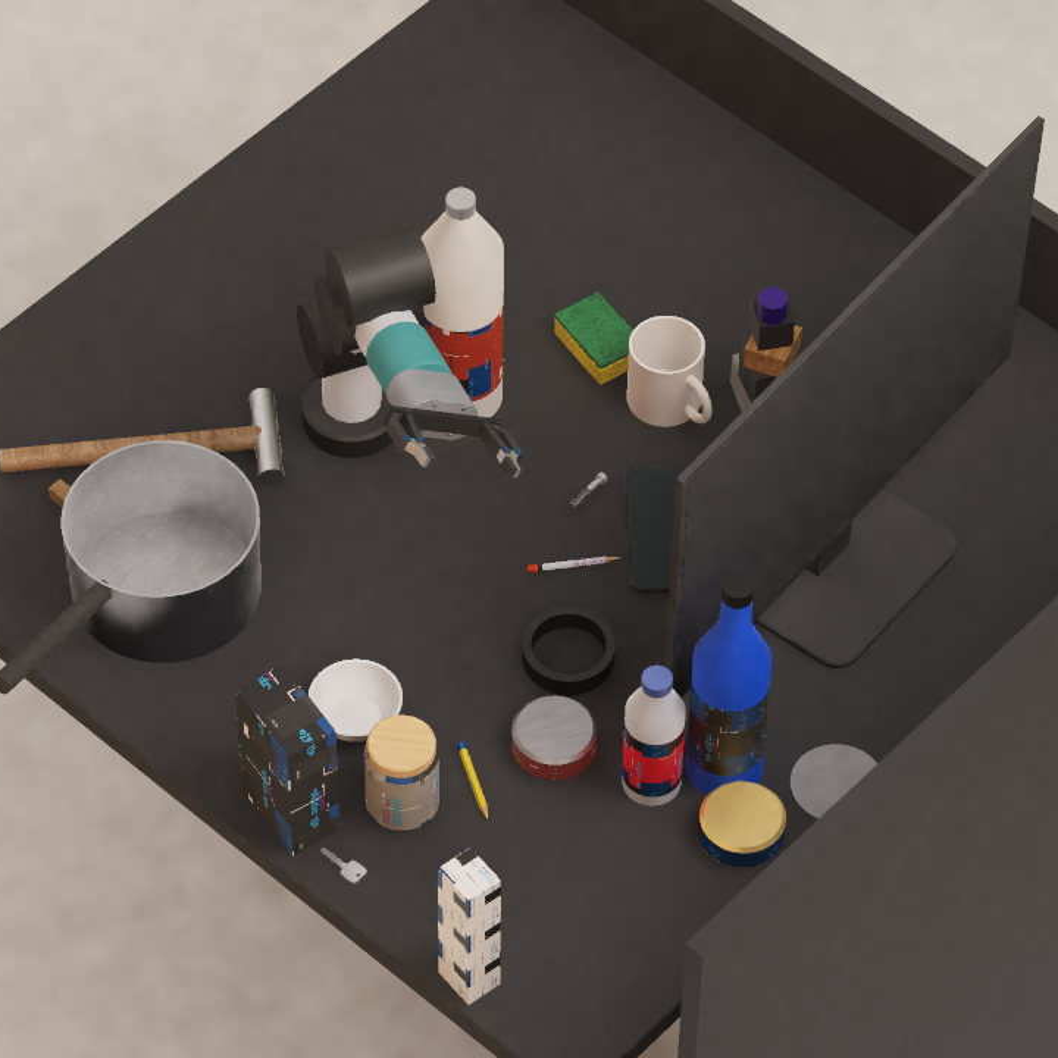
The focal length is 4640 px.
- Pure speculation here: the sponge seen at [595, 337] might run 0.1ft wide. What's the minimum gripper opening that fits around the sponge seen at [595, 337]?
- It's about 0.2ft across.
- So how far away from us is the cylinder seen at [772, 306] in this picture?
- Estimated at 15.6ft.
